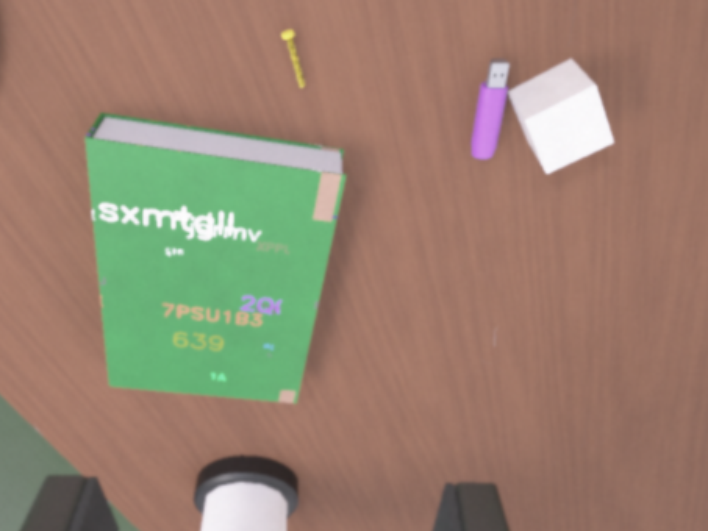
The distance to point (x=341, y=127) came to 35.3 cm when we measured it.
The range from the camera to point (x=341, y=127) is 35.3 cm.
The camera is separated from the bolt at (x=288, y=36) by 31.2 cm.
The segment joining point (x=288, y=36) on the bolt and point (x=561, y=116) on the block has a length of 14.9 cm.
